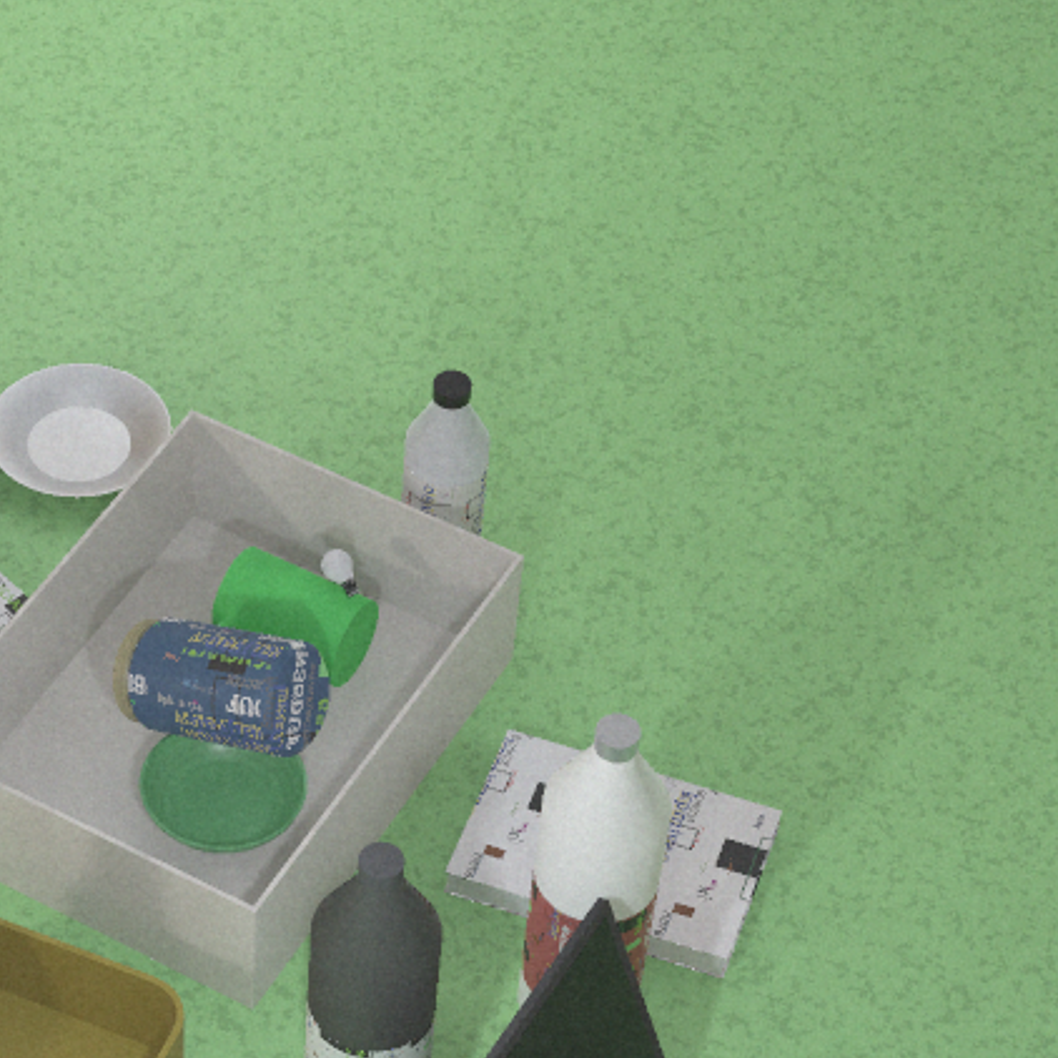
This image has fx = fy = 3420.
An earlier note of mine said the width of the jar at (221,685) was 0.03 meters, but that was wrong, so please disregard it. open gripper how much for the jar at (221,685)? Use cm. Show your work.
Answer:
Distance ~ 255.2 cm
Edge pixels: (210, 739), (232, 629)
Size in pixels = sqrt((232 - 210)**2 + (739 - 629)**2) = 112 px
True size = distance * size in pixels / focal length = 255.2 * 112 / 3420 = 8.4 cm
